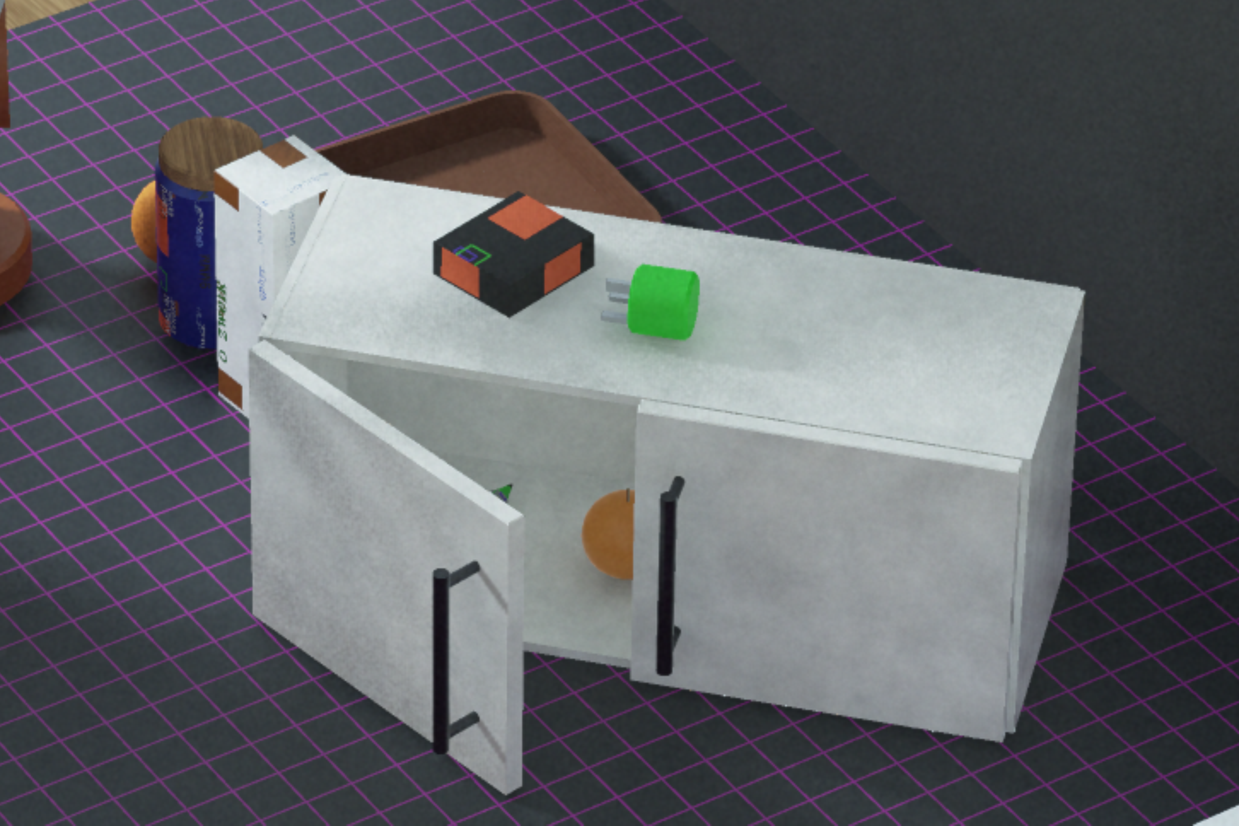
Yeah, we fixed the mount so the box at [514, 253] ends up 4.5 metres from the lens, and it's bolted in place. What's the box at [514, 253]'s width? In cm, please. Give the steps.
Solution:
Distance = 450.0 cm (as stated)
Opposite edges: (458, 287), (569, 220)
Span in pixels = sqrt((569 - 458)^2 + (287 - 220)^2) = 130 px
Focal length ≈ 7090 px
Actual span = distance * span in pixels / focal length = 450.0 * 130 / 7090 = 8.3 cm
